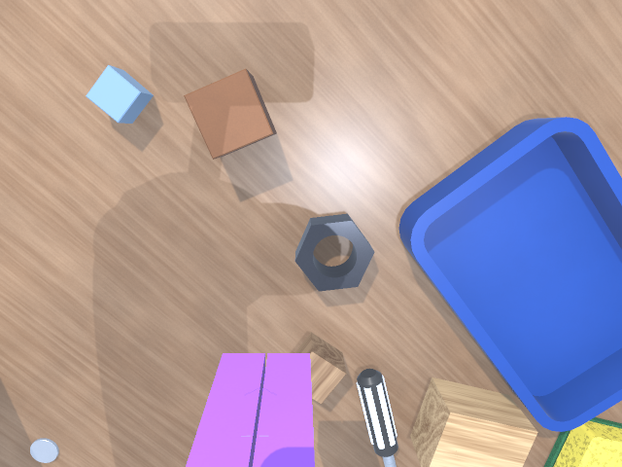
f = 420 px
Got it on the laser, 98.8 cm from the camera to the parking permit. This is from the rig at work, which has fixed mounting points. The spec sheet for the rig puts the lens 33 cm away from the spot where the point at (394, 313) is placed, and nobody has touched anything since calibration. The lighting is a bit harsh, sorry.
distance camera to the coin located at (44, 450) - 35 cm
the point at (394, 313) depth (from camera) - 33 cm
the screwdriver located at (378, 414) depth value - 32.7 cm
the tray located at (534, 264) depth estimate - 31.9 cm
